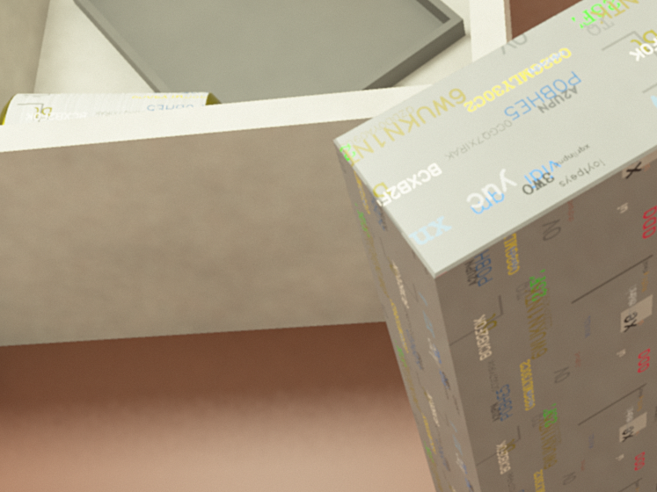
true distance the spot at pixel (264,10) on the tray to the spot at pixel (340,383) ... 25 cm.
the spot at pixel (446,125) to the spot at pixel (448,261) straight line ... 4 cm.
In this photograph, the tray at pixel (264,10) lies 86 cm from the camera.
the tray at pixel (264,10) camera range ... 86 cm.
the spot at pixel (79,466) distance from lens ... 72 cm.
